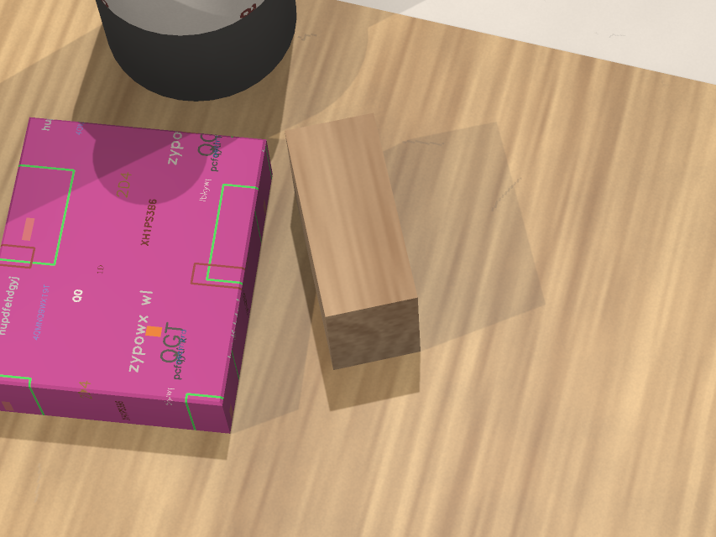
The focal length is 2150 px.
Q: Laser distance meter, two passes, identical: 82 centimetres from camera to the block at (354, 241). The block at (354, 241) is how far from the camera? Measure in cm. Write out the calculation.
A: Depth ≈ 82.0 cm (as stated)
There's nothing to calculate: the depth is 82.0 cm.
